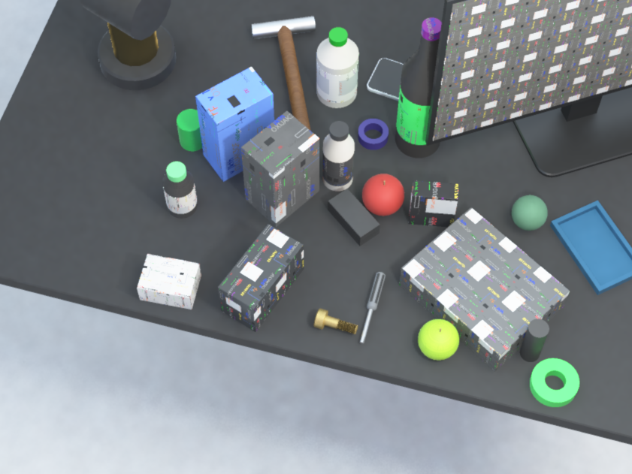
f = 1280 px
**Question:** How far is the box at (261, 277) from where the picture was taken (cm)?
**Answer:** About 193 cm

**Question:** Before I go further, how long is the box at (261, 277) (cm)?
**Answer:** About 15 cm

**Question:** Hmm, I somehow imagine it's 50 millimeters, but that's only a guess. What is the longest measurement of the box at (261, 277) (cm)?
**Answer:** About 15 cm

